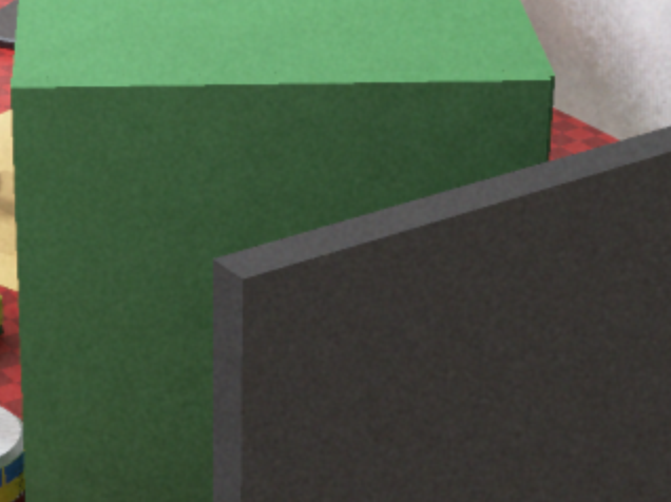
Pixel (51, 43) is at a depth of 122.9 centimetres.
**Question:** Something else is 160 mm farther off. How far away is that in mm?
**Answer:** 1389

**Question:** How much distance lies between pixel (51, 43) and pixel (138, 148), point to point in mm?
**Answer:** 83

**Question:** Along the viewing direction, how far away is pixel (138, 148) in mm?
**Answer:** 1193

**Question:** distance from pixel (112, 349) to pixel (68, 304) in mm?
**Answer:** 35

